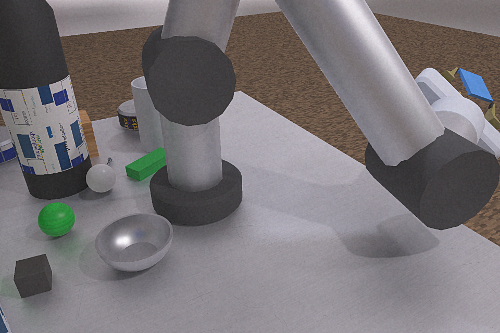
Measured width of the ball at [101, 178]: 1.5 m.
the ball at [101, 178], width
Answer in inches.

Roughly 1.5 in. The 1.5 m figure must have the wrong number or unit.

